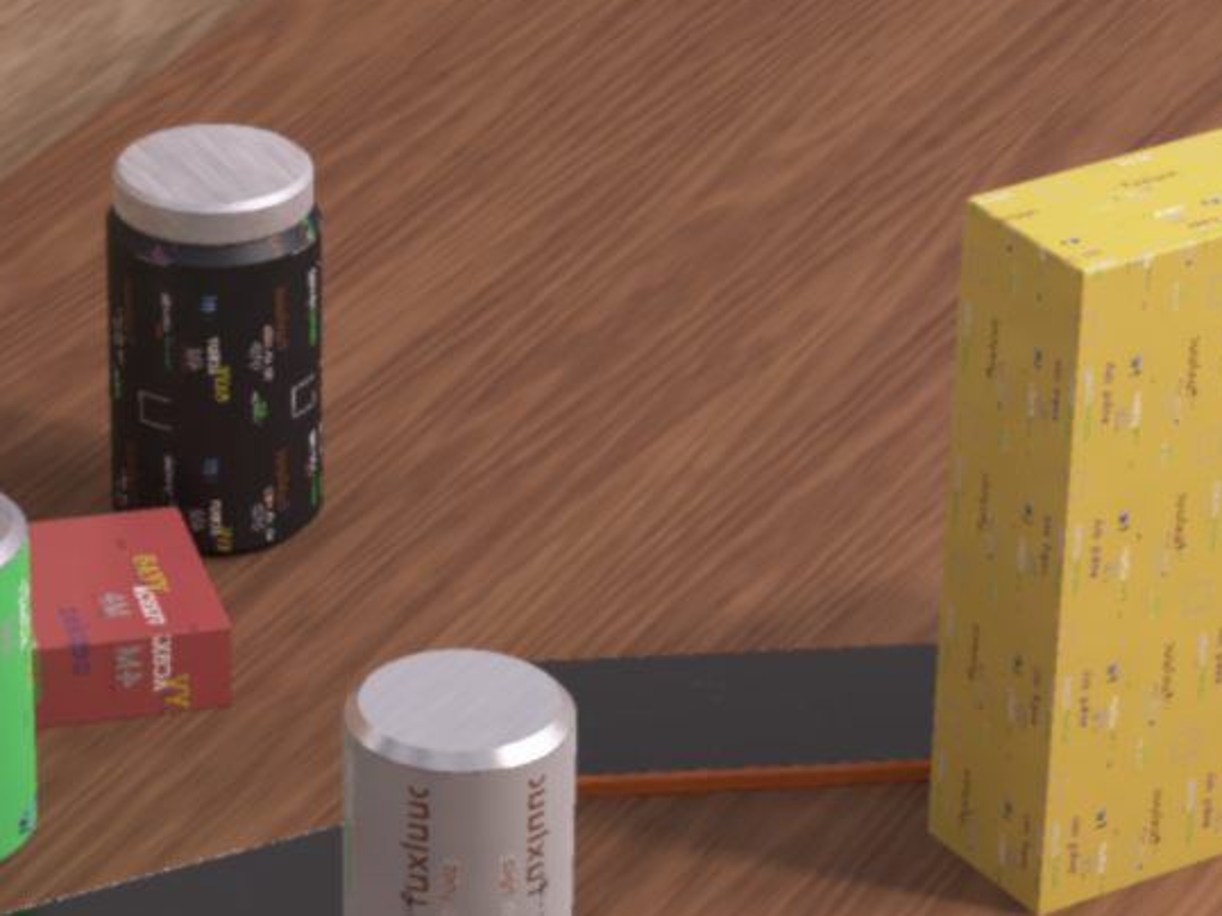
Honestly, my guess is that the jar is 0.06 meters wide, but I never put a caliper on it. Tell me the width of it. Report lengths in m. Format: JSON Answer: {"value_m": 0.07}
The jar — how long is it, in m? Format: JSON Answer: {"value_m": 0.14}
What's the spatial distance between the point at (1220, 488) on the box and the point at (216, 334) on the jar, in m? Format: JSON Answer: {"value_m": 0.36}
